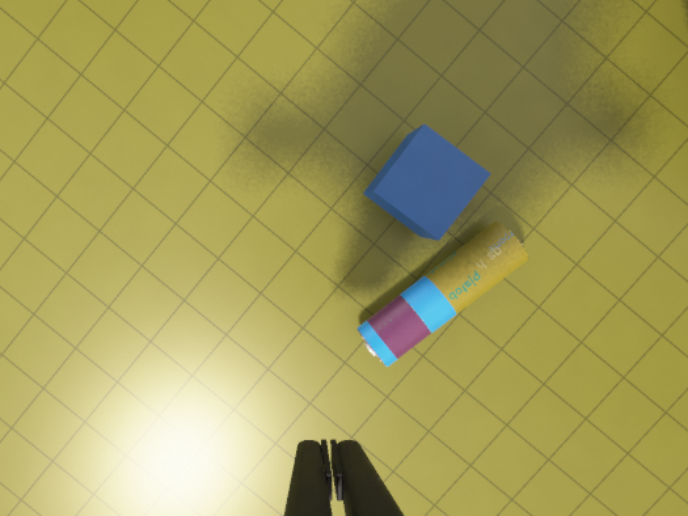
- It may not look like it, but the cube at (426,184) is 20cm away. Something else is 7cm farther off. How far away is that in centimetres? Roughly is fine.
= 27
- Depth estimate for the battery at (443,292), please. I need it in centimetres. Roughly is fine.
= 21
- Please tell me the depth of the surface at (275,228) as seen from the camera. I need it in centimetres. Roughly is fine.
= 22
